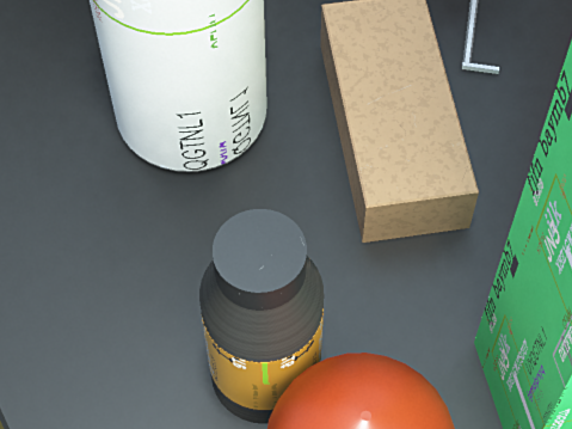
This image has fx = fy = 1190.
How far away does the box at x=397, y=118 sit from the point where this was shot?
19.2 inches

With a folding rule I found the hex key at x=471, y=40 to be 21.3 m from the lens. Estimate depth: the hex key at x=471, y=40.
Roughly 21.3 inches. The 21.3 m figure must have the wrong number or unit.

